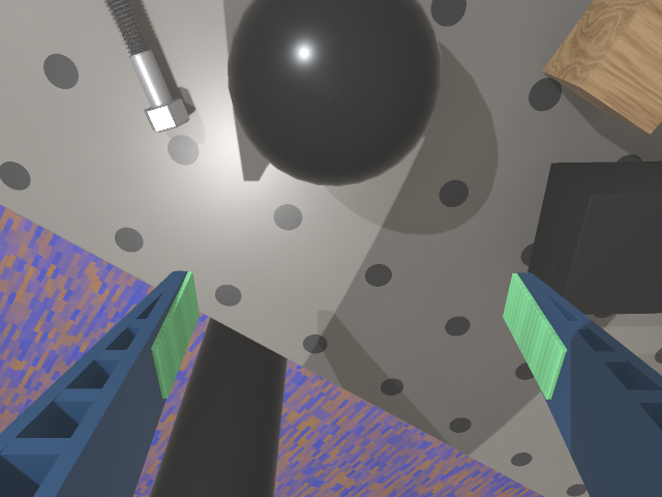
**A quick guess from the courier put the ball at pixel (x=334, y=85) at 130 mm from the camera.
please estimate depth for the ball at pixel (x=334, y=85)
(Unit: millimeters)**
113

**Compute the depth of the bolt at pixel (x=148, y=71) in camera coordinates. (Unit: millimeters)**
160

